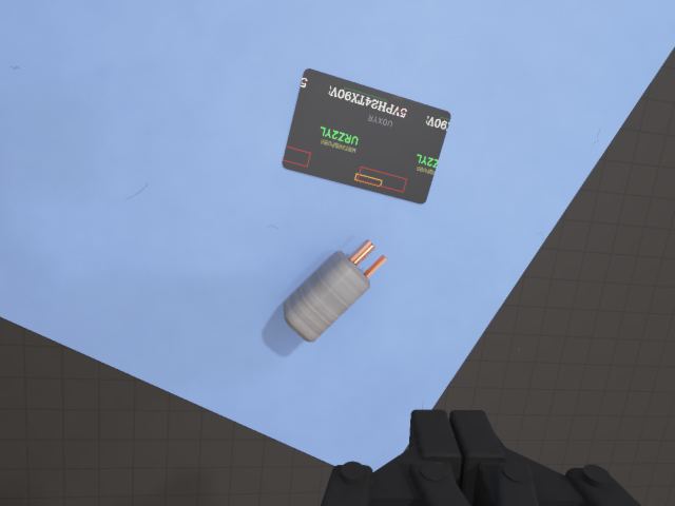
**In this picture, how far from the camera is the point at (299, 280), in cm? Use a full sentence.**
Measured from the camera, the point at (299, 280) is 26.9 centimeters away.

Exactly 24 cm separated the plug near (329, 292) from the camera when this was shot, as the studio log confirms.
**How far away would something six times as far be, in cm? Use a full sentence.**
It works out to 144 centimeters.

